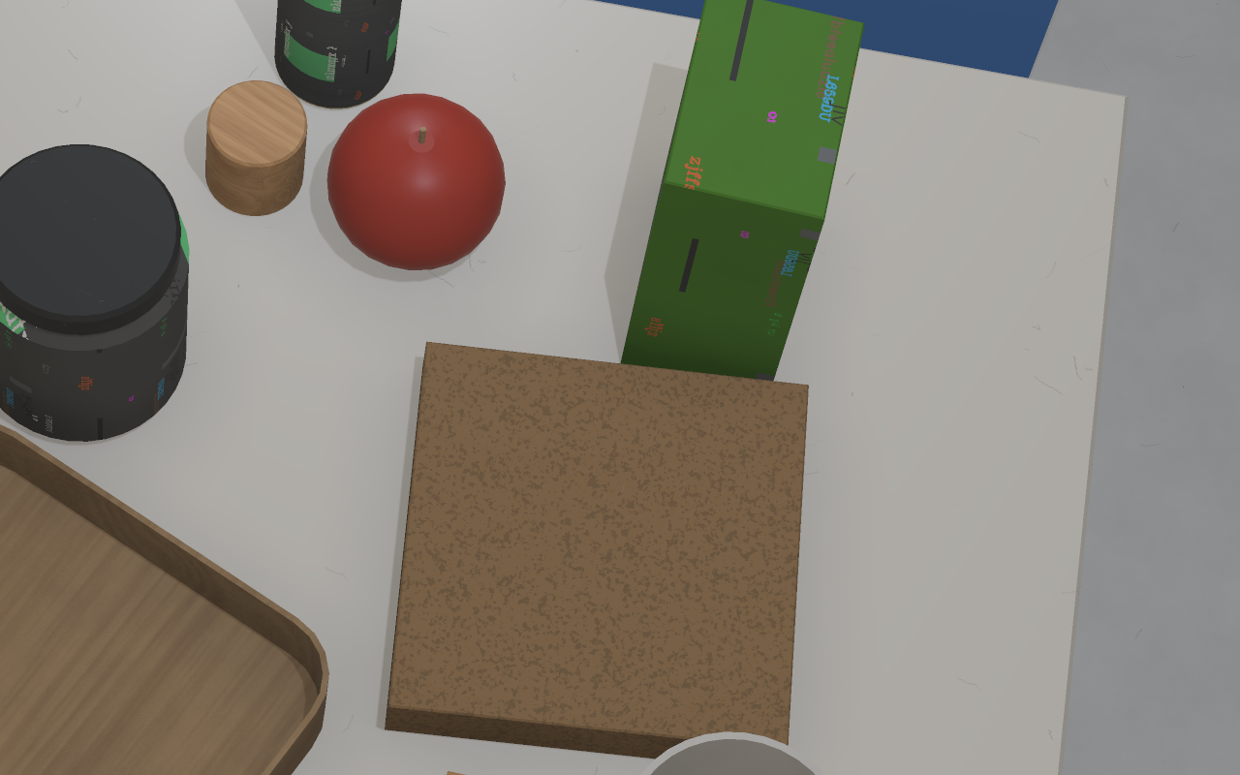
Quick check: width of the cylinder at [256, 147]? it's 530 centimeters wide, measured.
Roughly 4 centimeters. The 530 centimeters figure must have the wrong number or unit.
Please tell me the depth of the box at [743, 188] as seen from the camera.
163 centimeters
